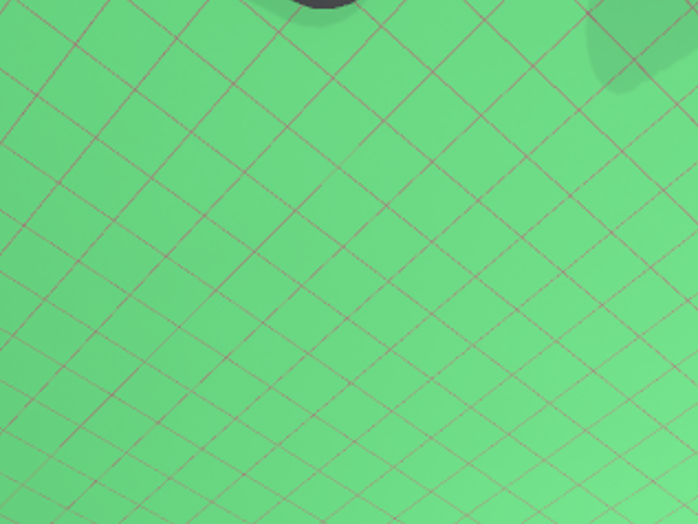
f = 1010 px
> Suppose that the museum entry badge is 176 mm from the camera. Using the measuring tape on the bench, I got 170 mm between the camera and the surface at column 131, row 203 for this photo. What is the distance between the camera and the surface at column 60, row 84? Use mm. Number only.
158
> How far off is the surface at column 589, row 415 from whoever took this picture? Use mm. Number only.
199
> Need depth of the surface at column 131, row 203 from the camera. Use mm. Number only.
170
